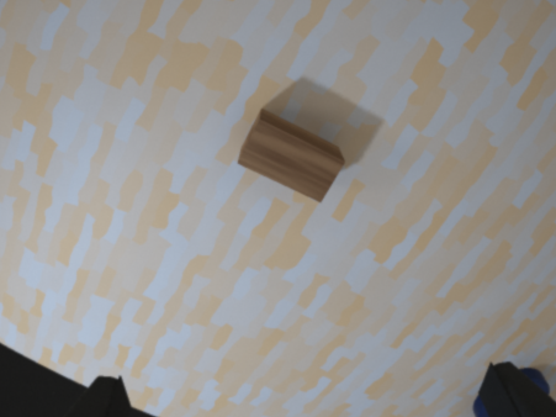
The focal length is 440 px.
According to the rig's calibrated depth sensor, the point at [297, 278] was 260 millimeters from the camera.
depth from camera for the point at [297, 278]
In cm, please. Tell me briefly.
The camera depth at the point at [297, 278] is 26cm.
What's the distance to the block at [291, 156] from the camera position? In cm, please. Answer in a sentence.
The z-distance from the camera to the block at [291, 156] is 20.2cm.
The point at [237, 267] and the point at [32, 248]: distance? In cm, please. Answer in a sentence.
The distance from the point at [237, 267] to the point at [32, 248] is 13.4cm.
